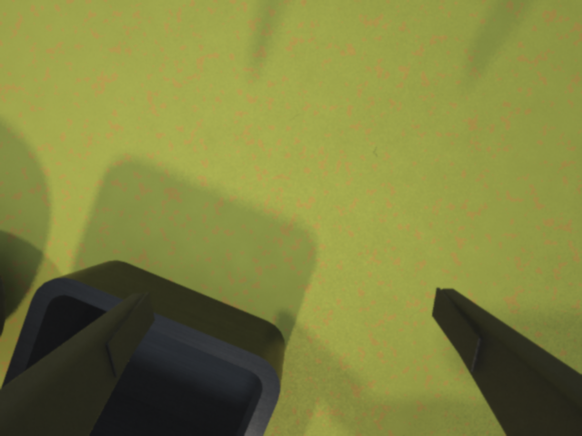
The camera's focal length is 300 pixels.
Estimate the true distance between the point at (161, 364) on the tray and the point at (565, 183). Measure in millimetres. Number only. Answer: 245
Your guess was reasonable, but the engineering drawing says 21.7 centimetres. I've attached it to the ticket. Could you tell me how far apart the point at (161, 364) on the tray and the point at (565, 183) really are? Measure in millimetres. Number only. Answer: 217
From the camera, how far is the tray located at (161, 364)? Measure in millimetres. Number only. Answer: 151
